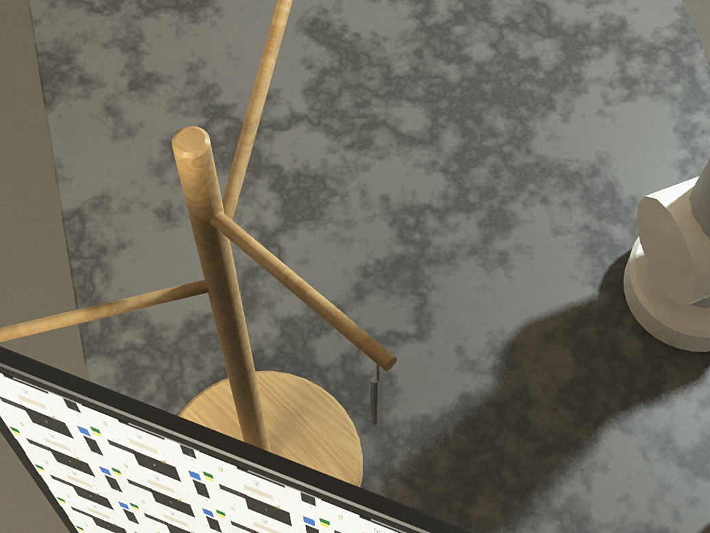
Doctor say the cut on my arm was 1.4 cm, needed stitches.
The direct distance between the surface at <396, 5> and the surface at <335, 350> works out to 34.6 cm.
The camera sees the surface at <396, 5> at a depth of 123.6 cm.
